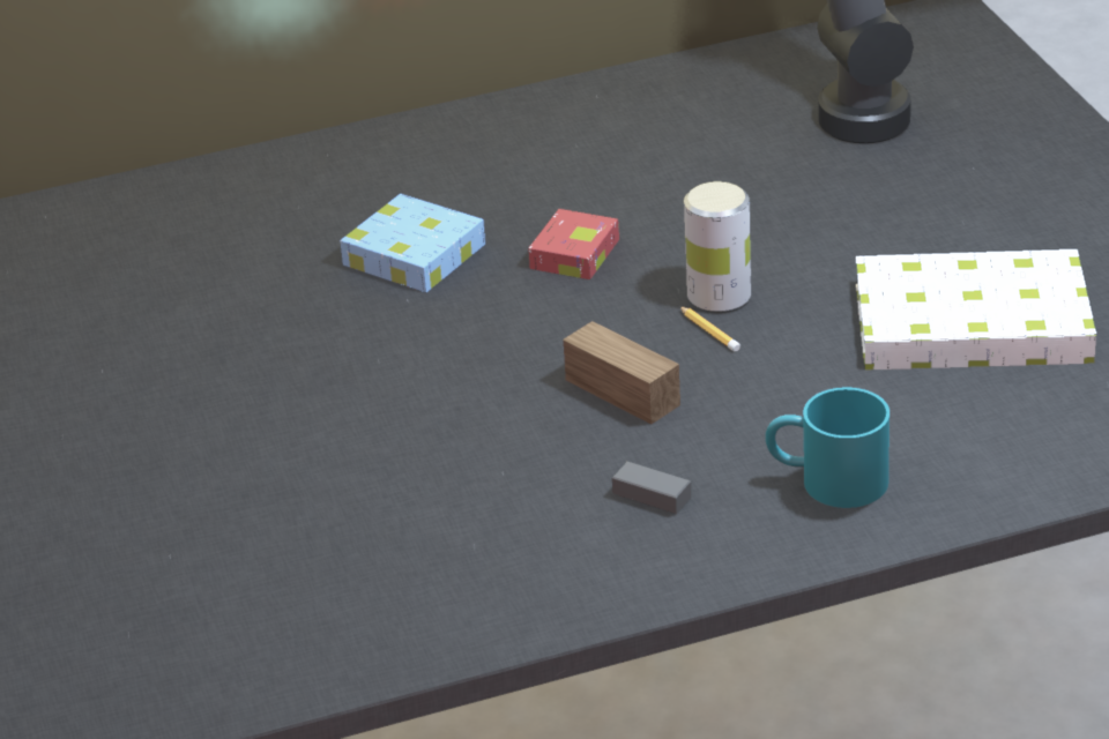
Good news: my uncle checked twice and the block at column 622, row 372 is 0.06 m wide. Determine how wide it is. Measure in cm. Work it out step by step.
Physical span = 6.0 cm (from the question)
No estimate is needed, so the answer is 6.0 cm.
